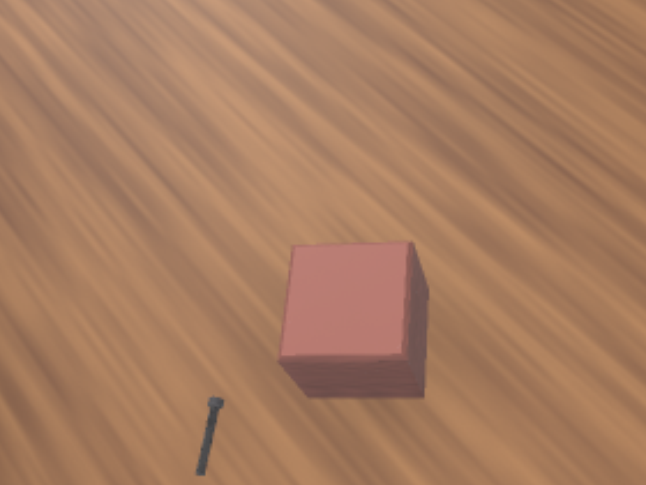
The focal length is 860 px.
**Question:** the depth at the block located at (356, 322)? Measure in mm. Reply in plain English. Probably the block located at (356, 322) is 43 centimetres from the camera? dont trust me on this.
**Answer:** Relative to the camera, the block located at (356, 322) sits at a depth of 228 millimeters.

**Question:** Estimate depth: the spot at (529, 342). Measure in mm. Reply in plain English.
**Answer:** Measured from the camera, the spot at (529, 342) is 249 millimeters away.

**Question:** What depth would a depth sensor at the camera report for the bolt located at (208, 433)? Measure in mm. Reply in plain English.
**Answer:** Relative to the camera, the bolt located at (208, 433) sits at a depth of 258 millimeters.

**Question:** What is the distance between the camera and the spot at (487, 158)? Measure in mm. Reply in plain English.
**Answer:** Along the camera's viewing axis, the spot at (487, 158) is 282 millimeters out.

